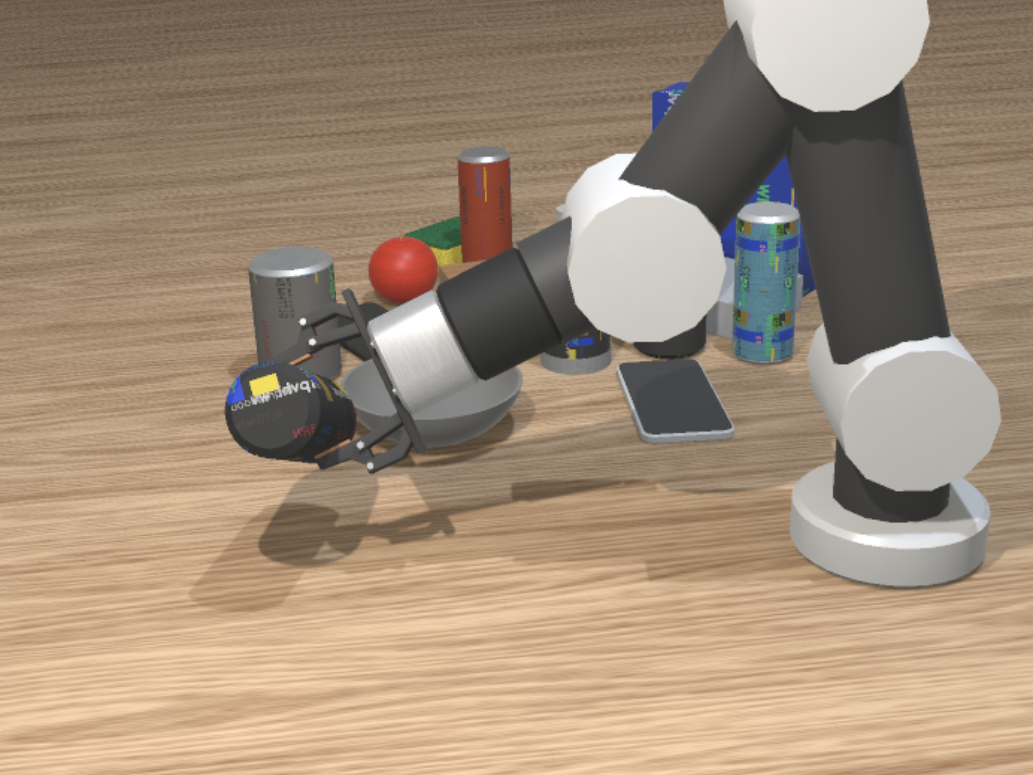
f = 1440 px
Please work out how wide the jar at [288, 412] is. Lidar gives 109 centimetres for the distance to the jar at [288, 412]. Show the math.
Distance from the camera ≈ 109.0 cm (given)
Edge pixels: (285, 460), (296, 367)
Span in the image = √((296 − 285)² + (460 − 367)²) = 94 px
True span = distance from the camera × span in the image / focal length = 109.0 × 94 / 1440 = 7.1 cm
